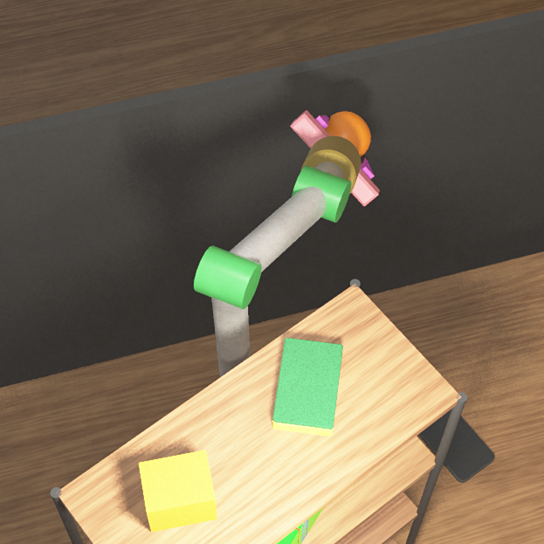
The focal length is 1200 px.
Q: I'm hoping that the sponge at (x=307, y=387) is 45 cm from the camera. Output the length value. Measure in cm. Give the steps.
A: Depth ≈ 127.5 cm
Edges: (302, 431), (313, 340)
Size in the image = √((313 - 302)² + (431 - 340)²) = 92 px
True size = depth · size in the image / focal length = 127.5 · 92 / 1200 = 9.8 cm
